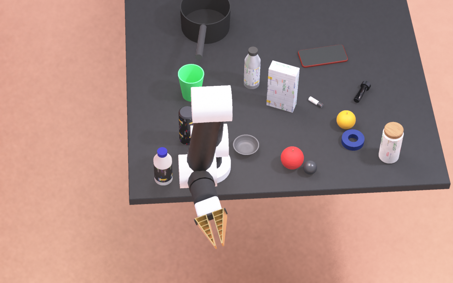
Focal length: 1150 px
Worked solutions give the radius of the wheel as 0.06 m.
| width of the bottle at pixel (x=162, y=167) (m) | 0.05 |
